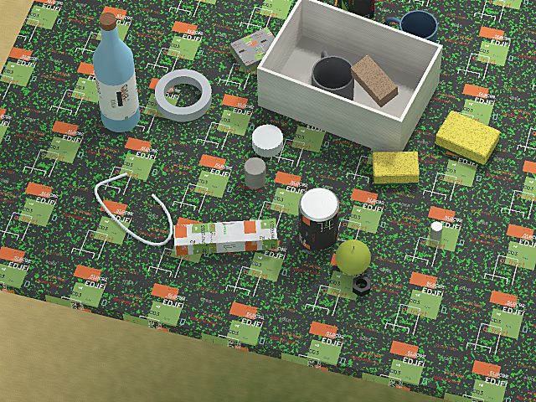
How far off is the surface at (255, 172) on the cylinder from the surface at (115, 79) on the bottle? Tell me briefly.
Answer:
Approximately 0.31 metres.
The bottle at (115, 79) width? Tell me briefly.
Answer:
0.08 metres wide.
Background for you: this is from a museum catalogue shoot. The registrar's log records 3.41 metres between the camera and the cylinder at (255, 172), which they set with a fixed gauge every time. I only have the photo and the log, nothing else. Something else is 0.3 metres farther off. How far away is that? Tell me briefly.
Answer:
It works out to 3.71 metres.
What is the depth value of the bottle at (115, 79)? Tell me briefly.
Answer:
That's 3.38 metres.
